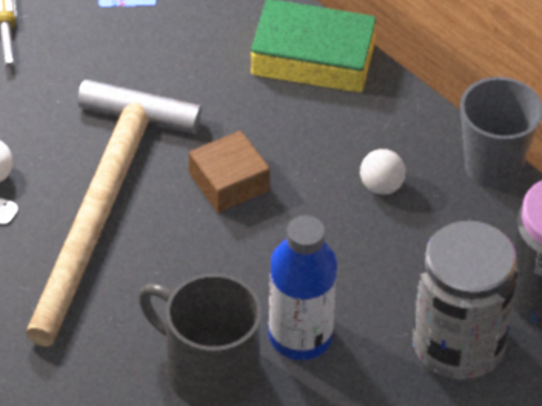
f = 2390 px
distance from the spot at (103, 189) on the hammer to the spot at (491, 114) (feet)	1.2
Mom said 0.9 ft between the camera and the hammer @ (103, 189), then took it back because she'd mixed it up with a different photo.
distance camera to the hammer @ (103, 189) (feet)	6.9
